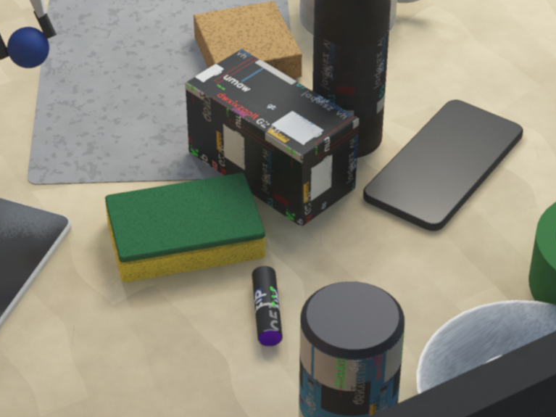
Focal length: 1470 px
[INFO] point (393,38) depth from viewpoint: 134 cm
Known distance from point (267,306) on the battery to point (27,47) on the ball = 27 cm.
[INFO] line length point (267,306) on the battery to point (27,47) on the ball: 27 cm
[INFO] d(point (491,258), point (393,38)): 29 cm
